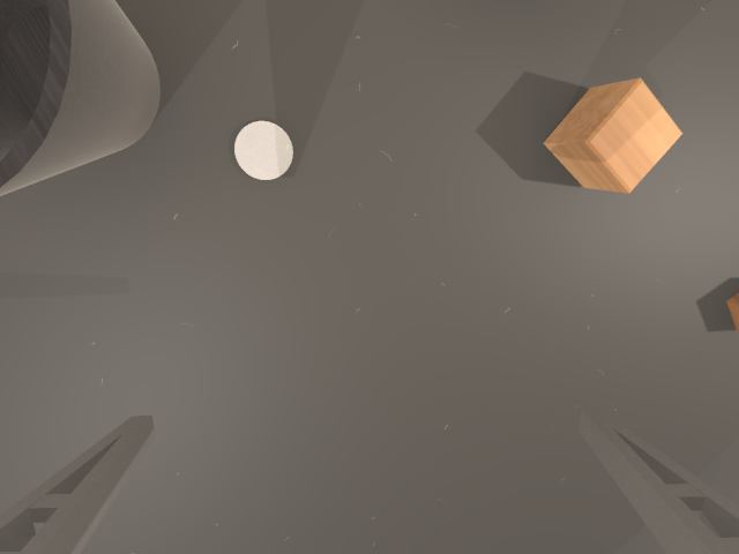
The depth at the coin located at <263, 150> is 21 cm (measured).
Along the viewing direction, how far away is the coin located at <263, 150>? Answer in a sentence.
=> The distance from the camera to the coin located at <263, 150> is 21 cm.
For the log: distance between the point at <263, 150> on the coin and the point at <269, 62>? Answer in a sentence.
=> A string stretched from the point at <263, 150> on the coin to the point at <269, 62> would measure 4 cm.
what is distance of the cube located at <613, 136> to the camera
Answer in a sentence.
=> The cube located at <613, 136> is at a depth of 20.4 cm.
